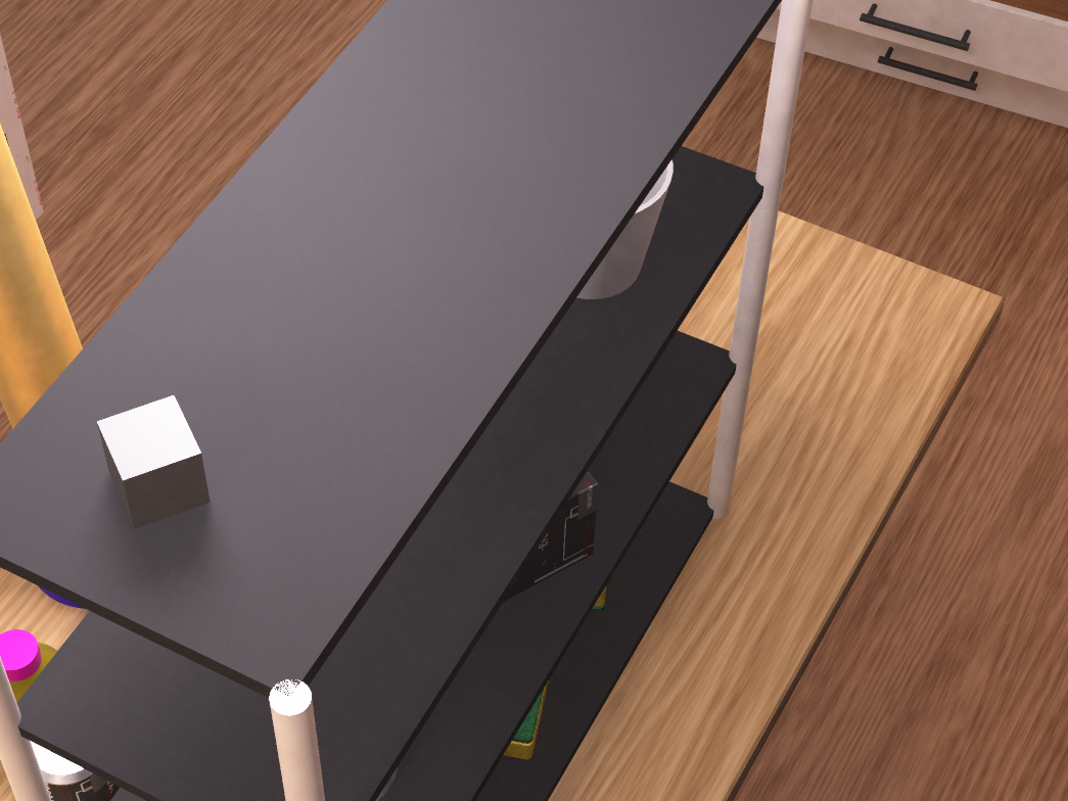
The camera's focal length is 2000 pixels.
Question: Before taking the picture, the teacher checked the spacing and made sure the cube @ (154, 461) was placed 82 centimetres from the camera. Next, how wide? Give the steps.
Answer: Depth ≈ 82.0 cm, as given
Opposite edges: (112, 476), (197, 446)
Size in the image = √((197 − 112)² + (476 − 446)²) = 90 px
True size = depth × size in the image ÷ focal length = 82.0 × 90 ÷ 2000 = 3.7 cm
